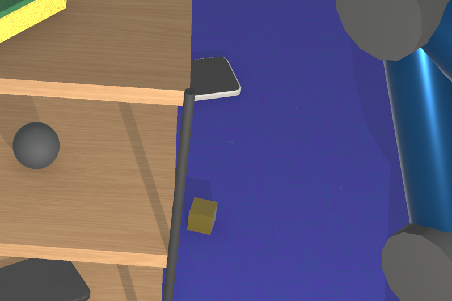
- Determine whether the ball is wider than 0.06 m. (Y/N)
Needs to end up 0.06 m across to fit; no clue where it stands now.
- N
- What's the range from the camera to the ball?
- Looks like 1.36 m.
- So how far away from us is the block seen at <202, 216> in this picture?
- 1.61 m or so.
